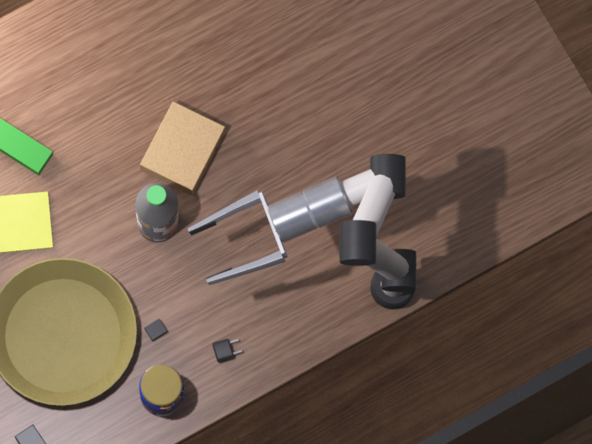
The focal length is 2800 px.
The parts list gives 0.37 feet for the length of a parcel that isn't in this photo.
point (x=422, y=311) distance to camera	17.7 feet
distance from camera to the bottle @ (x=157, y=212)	14.4 feet
